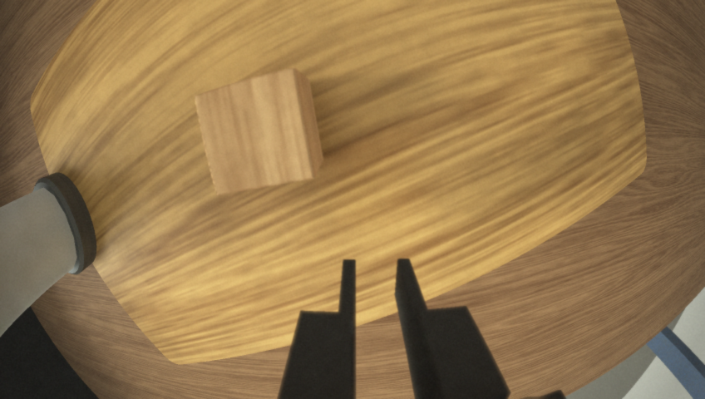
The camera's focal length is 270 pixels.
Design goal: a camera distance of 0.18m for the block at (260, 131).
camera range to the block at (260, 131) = 0.093m
